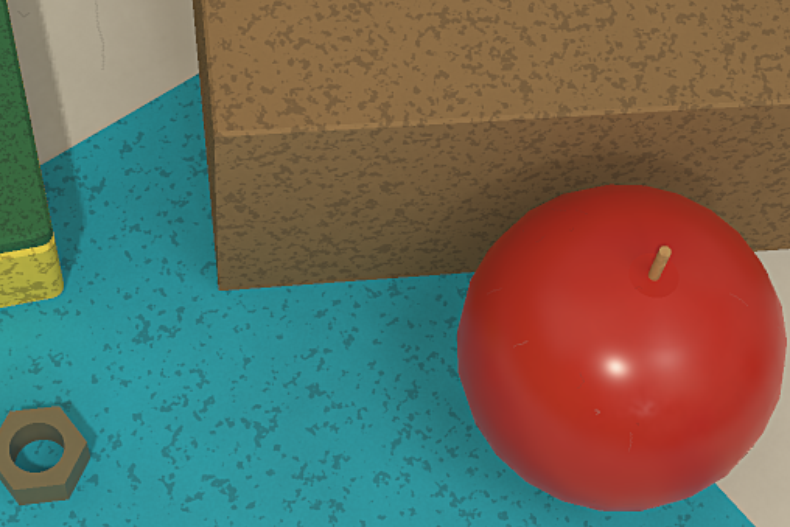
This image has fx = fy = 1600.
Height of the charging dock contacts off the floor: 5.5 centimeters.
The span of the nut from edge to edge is 2 centimeters.
